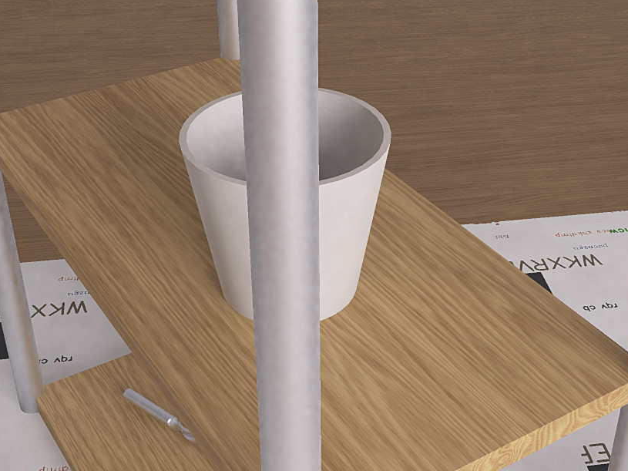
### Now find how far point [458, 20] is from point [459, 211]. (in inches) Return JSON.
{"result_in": 42.3}

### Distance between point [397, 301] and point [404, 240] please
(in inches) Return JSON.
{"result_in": 1.9}

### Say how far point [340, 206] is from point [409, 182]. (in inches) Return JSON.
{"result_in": 80}

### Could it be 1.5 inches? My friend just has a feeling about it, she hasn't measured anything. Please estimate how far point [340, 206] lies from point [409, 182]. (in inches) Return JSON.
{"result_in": 80}

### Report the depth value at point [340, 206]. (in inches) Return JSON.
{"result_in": 16.1}

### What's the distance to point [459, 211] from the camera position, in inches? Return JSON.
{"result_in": 91.6}

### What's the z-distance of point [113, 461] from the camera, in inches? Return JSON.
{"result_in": 26.3}

